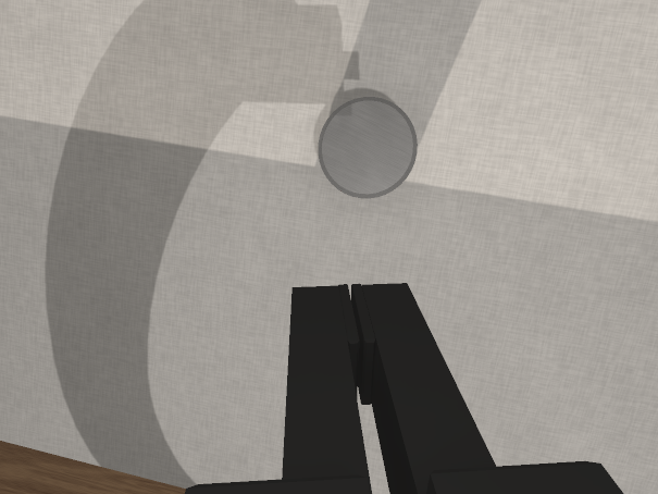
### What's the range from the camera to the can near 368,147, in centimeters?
30.2 cm.

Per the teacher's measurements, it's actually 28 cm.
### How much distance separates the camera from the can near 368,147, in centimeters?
28 cm.

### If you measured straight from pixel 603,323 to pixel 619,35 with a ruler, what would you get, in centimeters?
23.4 cm.

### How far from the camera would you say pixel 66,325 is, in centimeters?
37.5 cm.

